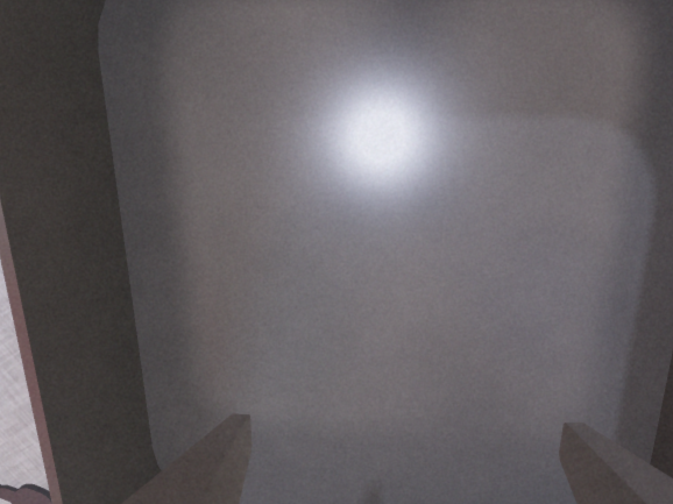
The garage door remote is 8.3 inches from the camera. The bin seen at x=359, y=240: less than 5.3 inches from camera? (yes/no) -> no
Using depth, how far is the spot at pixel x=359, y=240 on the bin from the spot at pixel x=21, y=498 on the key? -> 8.5 inches
